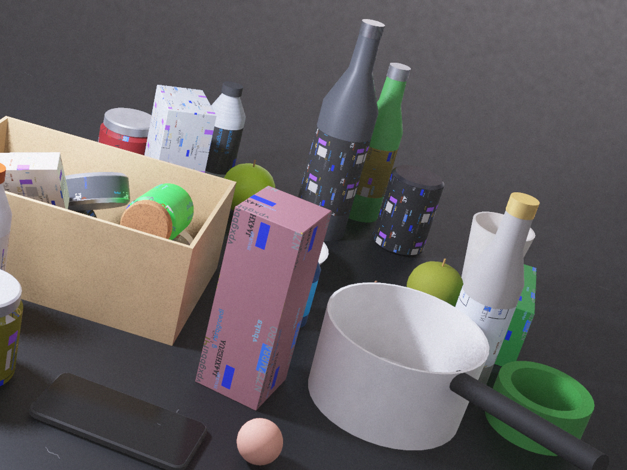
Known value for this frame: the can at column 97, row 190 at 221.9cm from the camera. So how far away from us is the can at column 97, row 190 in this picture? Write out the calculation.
Distance ≈ 221.9 cm (as stated)
No estimate is needed, so the answer is 221.9 cm.
